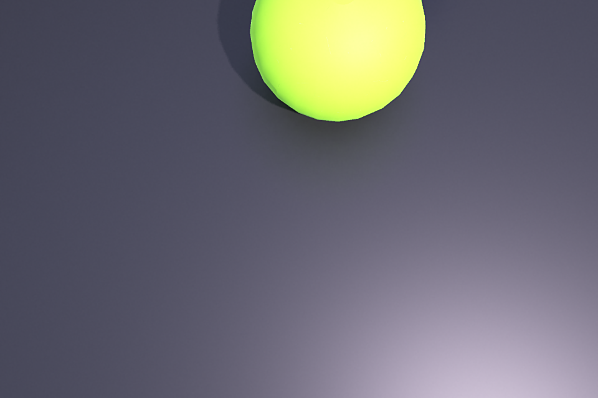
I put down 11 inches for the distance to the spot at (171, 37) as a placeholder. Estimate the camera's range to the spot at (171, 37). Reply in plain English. The z-distance from the camera to the spot at (171, 37) is 11.8 inches.
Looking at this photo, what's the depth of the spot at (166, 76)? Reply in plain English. The z-distance from the camera to the spot at (166, 76) is 11.7 inches.
